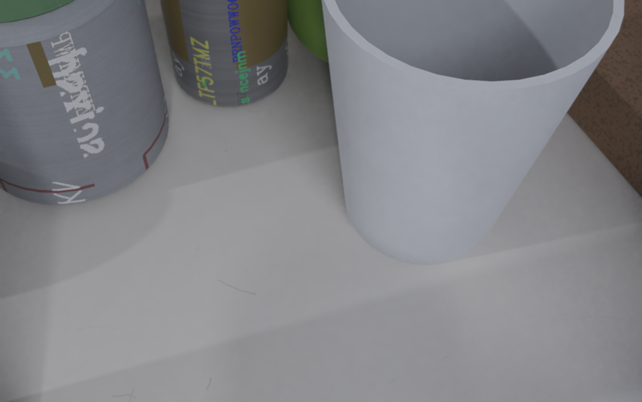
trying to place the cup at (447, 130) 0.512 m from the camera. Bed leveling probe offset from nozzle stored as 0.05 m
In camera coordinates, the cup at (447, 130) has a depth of 0.208 m.
